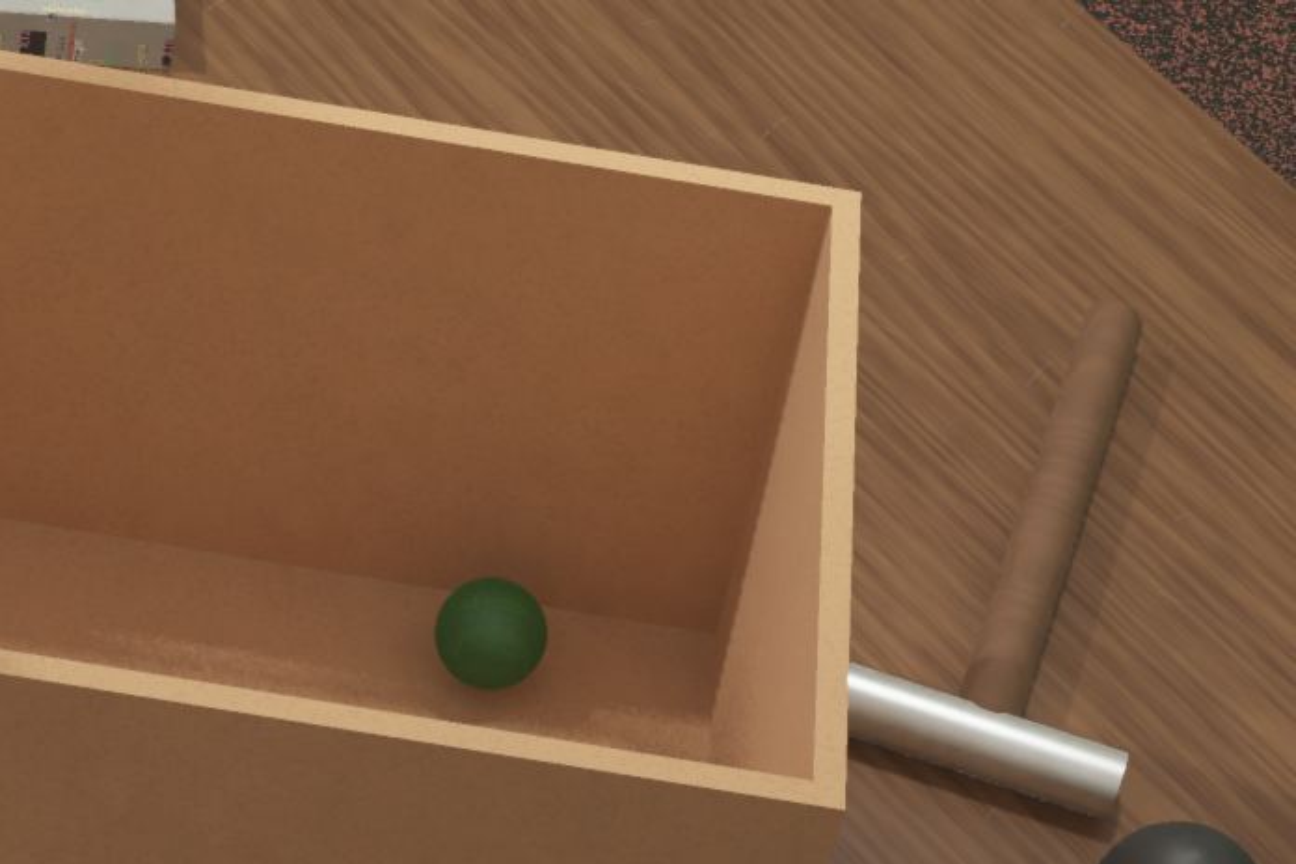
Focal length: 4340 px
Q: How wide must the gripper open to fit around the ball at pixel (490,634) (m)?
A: 0.04
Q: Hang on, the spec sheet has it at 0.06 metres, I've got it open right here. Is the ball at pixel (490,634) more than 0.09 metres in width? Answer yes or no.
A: no
